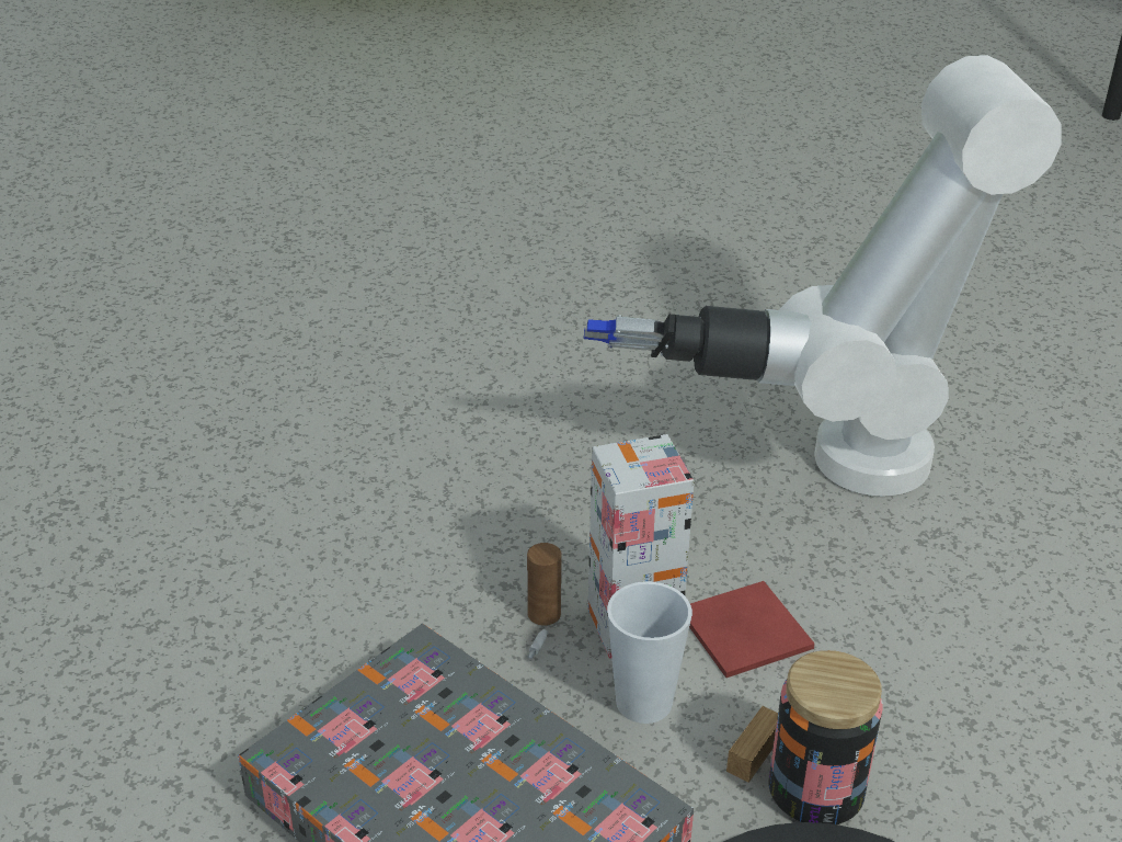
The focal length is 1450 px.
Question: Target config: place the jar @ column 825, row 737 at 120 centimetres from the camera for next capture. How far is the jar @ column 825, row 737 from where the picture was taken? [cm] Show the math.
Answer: True span ≈ 7.6 cm
Endpoints: (776, 730), (874, 744)
Span in the image = √((874 - 776)² + (744 - 730)²) = 99 px
Distance = focal length × true span / span in the image = 1450 × 7.6 / 99 = 111.3 cm
